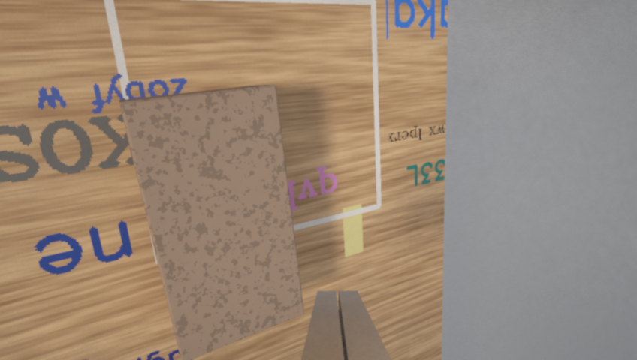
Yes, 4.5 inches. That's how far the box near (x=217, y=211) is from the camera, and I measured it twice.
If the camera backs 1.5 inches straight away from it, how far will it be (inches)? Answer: 6 inches.
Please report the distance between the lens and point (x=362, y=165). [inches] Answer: 6.6 inches.
